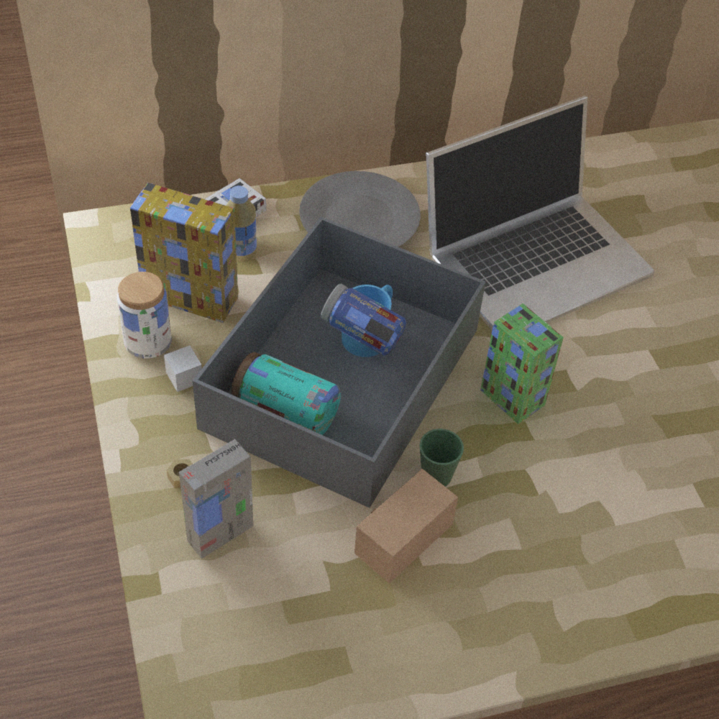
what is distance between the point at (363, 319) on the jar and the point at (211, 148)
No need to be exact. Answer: 0.6 meters
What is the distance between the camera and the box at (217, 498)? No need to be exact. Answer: 1.7 meters
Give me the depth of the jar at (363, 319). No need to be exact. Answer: 1.8 meters
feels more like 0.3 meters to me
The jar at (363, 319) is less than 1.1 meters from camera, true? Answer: nope
